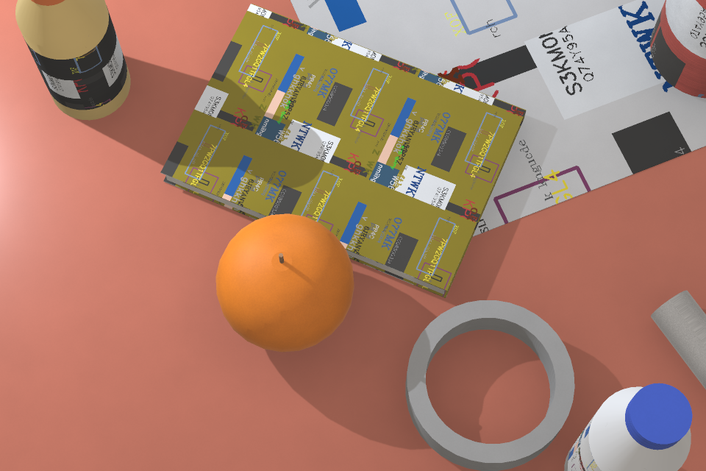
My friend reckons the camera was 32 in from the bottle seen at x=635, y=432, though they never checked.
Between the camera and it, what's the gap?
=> 25 in
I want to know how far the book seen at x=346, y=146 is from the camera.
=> 33 in
